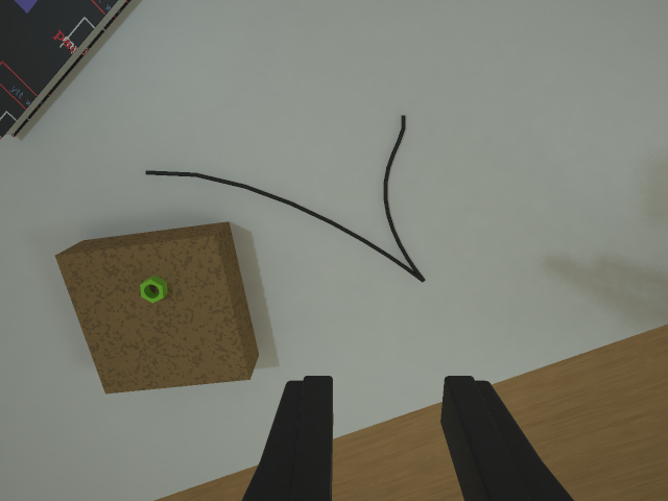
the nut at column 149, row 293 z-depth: 32 cm
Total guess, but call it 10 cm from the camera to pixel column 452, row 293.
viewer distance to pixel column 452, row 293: 36 cm
